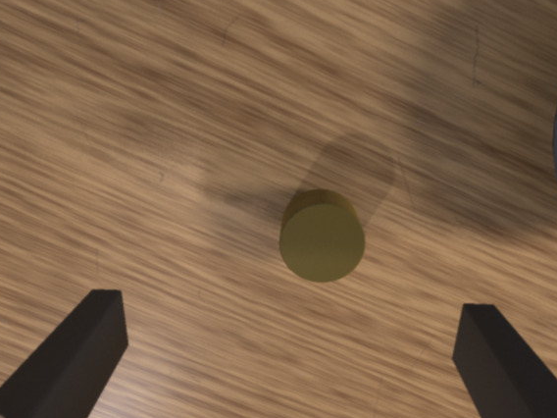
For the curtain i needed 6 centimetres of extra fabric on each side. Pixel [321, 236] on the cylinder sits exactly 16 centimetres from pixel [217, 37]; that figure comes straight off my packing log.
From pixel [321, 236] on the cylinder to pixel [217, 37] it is 16 centimetres.
